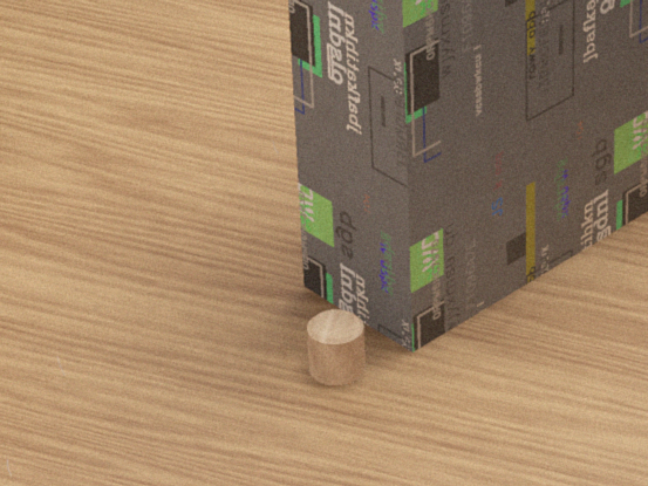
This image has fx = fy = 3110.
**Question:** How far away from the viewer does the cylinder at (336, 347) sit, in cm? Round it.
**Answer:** Depth: 113cm.

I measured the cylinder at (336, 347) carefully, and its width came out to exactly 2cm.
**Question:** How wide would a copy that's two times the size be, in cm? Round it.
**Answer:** That comes to 4cm.

